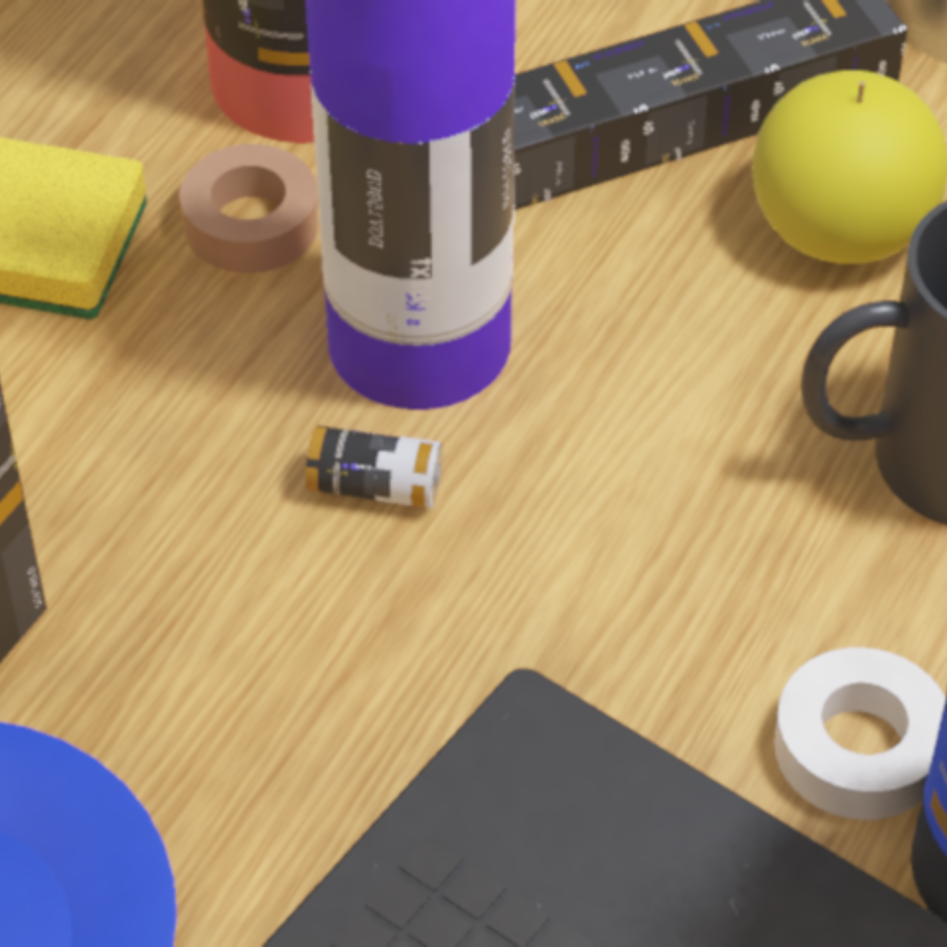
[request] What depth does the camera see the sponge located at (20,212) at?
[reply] 116.1 centimetres
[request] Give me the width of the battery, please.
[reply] 2.5 centimetres
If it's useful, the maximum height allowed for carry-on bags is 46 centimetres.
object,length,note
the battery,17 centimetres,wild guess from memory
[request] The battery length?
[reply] 5.2 centimetres
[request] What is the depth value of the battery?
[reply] 107.7 centimetres
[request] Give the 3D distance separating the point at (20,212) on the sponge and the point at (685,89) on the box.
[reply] 28.6 centimetres
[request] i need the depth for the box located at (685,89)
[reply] 118.7 centimetres
